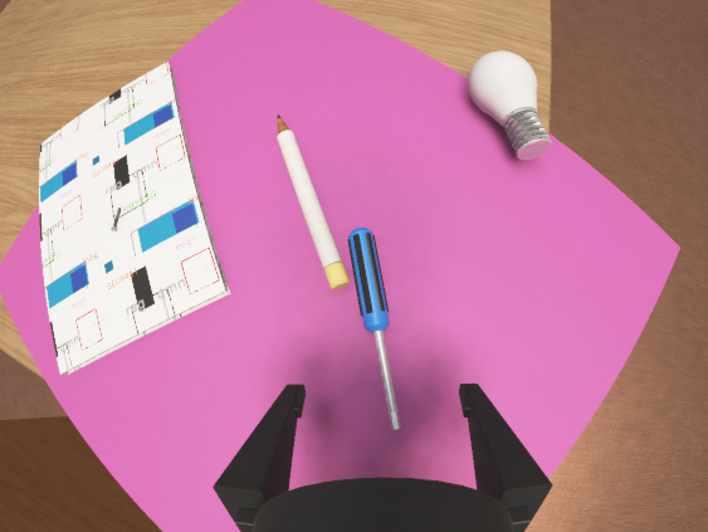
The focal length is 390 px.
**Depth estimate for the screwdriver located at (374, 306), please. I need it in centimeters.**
About 21 cm.

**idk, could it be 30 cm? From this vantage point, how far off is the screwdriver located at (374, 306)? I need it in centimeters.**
About 21 cm.

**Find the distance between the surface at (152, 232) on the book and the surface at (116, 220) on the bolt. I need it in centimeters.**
About 3 cm.

